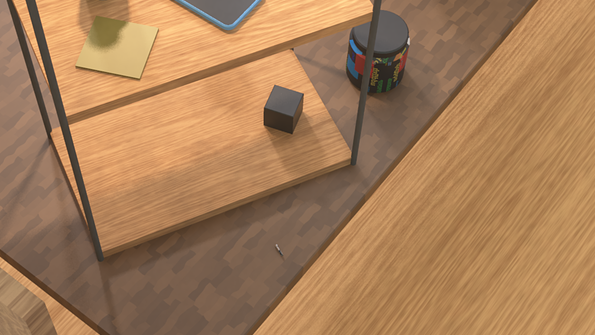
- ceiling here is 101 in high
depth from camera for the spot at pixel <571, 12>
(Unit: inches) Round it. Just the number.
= 107
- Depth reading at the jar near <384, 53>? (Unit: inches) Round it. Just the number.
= 59
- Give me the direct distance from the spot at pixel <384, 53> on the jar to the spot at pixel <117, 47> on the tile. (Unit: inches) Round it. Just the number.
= 18
